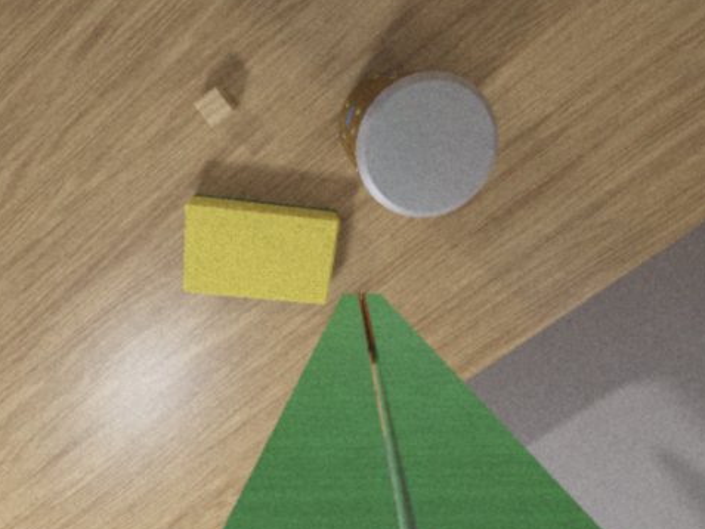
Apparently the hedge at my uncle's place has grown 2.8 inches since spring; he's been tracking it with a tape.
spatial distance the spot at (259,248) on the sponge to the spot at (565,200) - 9.7 inches.
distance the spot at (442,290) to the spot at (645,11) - 9.8 inches.
